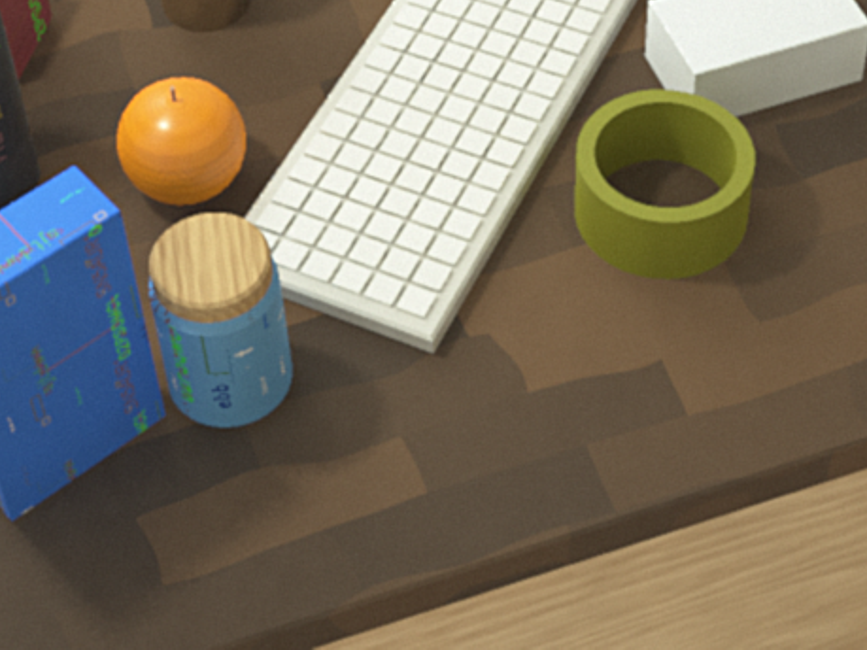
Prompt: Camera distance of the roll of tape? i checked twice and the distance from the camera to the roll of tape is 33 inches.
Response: 33 inches.

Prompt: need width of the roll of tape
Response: 2.6 inches.

